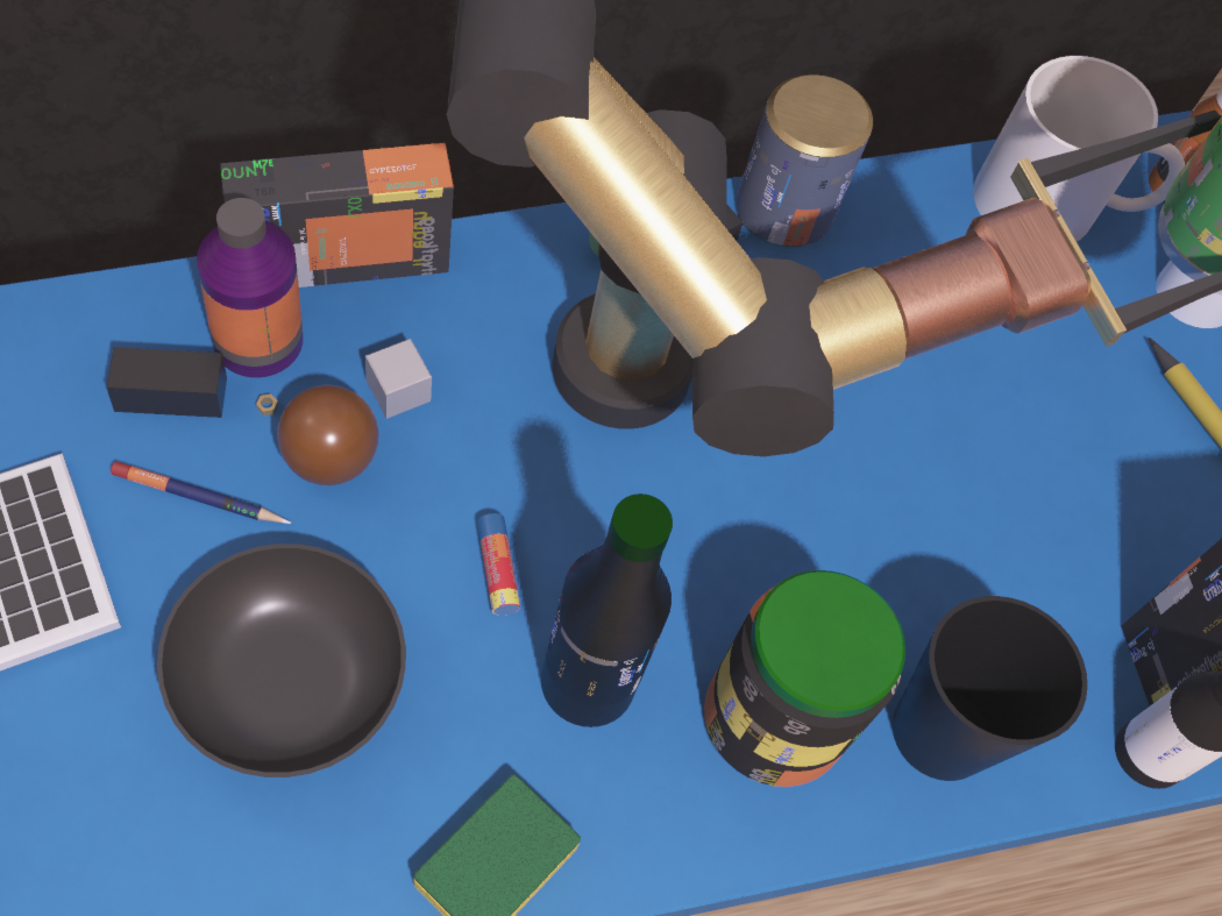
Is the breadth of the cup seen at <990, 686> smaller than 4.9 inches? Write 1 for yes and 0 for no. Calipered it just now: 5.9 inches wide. 0
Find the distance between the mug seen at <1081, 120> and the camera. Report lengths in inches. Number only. 56
